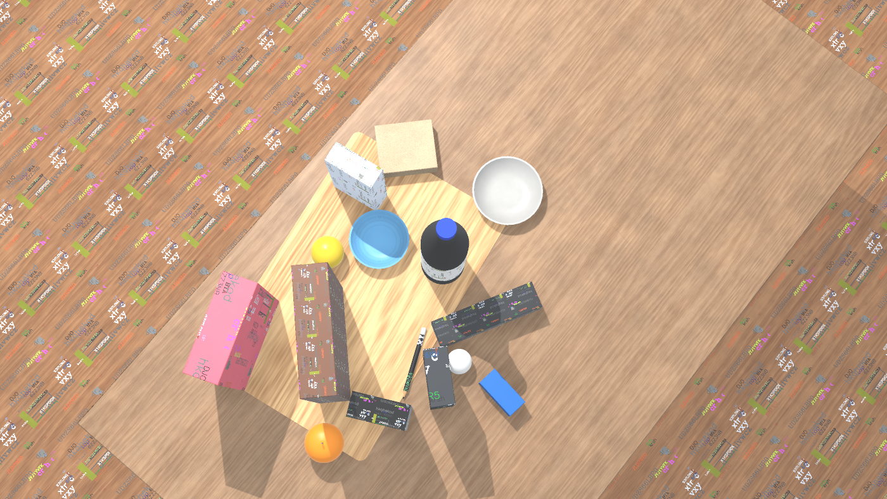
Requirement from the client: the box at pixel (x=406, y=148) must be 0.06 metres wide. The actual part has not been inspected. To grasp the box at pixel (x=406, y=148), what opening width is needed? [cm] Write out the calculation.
Depth ≈ 168.9 cm
Endpoints: (378, 152), (434, 145)
Size in the image = √((434 − 378)² + (152 − 145)²) = 56 px
Focal length ≈ 960 px
Real size = depth × size in the image / focal length = 168.9 × 56 / 960 = 9.9 cm
